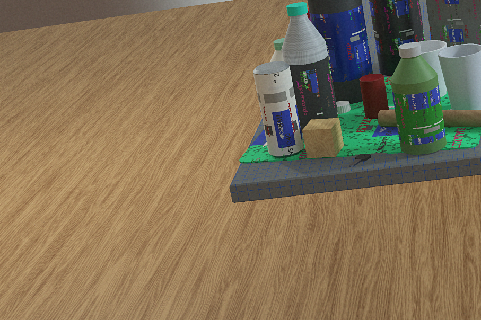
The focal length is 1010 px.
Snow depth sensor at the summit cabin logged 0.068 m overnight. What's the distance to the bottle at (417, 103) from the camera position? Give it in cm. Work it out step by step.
Physical span ≈ 15.5 cm
Edge pixels: (408, 43), (424, 154)
Apparent span = √((424 - 408)² + (154 - 43)²) = 112 px
Depth = focal length · physical span / apparent span = 1010 · 15.5 / 112 = 139.8 cm
